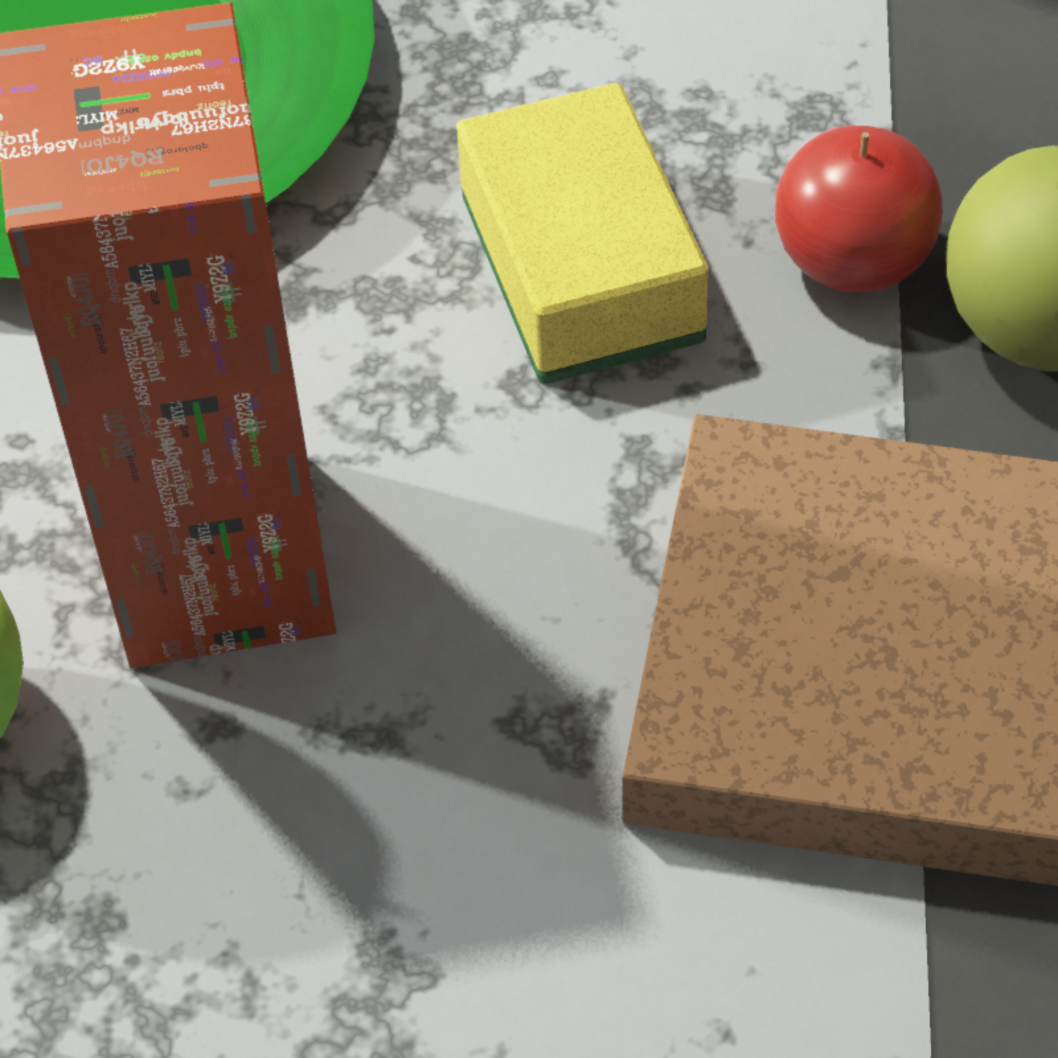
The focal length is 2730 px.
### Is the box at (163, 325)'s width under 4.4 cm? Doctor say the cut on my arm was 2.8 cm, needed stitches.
no

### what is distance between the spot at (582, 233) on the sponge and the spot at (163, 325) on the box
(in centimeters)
about 22.3 cm

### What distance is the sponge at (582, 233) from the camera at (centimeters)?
about 94.7 cm

